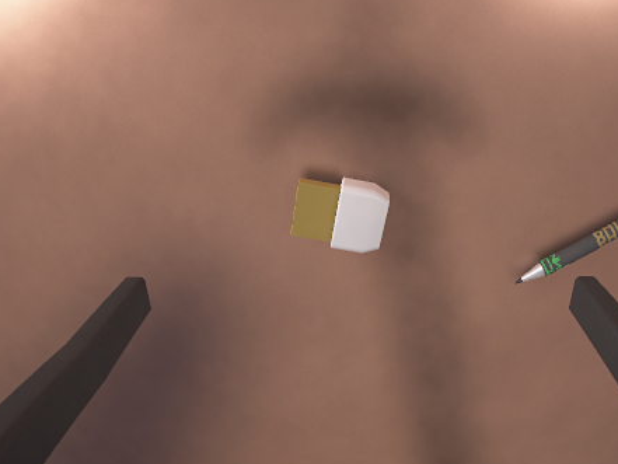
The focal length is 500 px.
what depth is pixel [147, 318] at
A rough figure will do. 0.23 meters, roughly.
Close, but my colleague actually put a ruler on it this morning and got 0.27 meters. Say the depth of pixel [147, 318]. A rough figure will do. That's 0.27 meters.
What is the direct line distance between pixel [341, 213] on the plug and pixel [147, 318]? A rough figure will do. Straight line: 0.13 meters.
